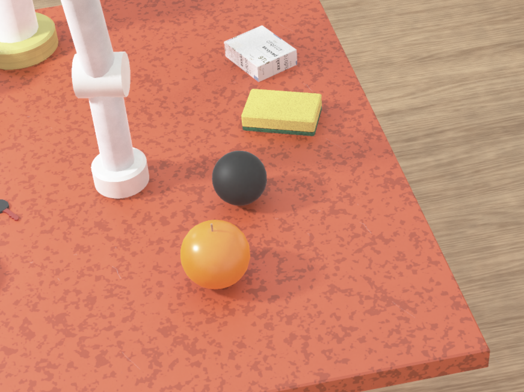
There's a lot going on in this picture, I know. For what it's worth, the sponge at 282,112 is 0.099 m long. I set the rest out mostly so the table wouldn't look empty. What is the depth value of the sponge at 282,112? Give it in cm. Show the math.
Real size ≈ 9.9 cm (given)
Opposite edges: (243, 109), (320, 115)
Size in the image = √((320 − 243)² + (115 − 109)²) = 77 px
Focal length ≈ 1010 px
Depth = focal length × real size ÷ size in the image = 1010 × 9.9 ÷ 77 = 129.9 cm
